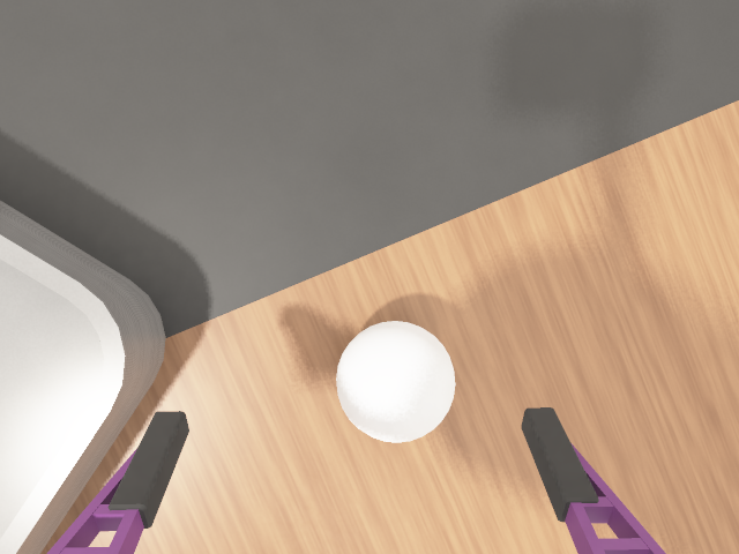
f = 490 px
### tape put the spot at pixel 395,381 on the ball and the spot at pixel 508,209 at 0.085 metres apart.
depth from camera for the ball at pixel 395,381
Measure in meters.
0.144 metres

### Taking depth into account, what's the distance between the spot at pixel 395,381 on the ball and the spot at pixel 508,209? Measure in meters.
0.085 metres

